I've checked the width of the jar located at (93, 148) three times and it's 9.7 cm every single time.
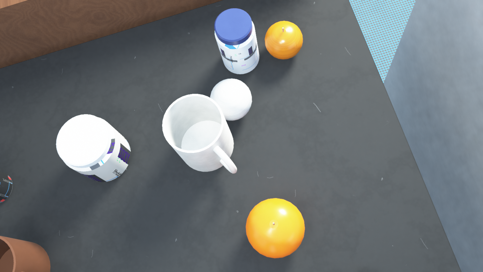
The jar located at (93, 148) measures 9.7 cm across.
